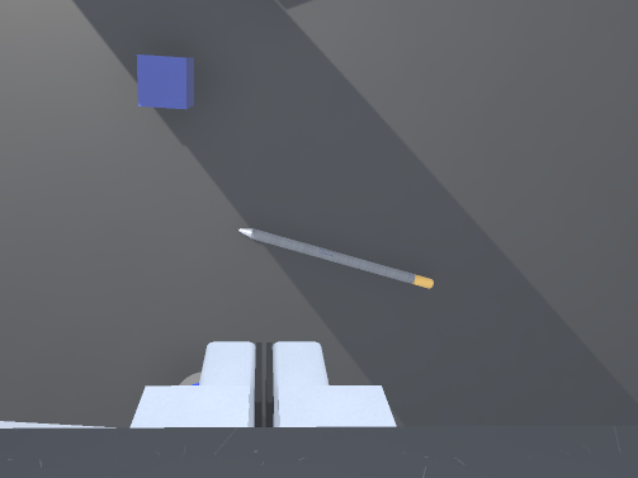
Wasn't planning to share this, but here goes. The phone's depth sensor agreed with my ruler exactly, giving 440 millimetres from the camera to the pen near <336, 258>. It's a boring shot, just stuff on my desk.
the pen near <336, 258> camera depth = 440 millimetres
